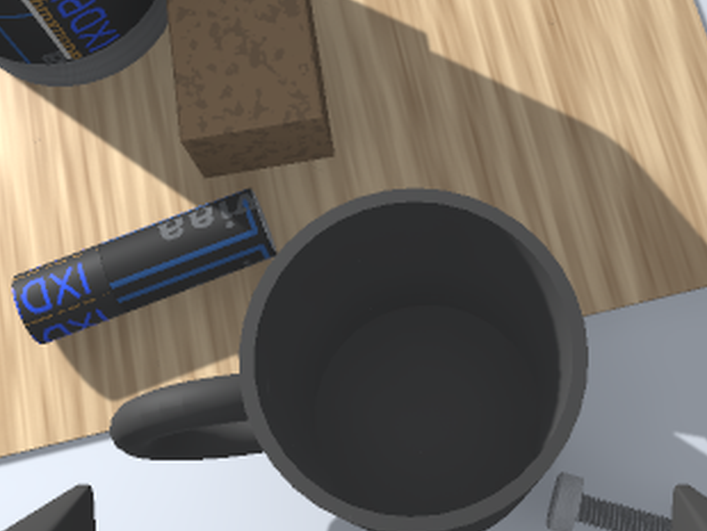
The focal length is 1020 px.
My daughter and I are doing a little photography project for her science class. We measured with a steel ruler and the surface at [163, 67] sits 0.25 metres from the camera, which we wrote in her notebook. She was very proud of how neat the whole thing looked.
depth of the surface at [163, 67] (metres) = 0.25
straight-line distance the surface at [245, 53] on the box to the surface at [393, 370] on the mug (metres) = 0.08
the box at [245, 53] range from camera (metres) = 0.22
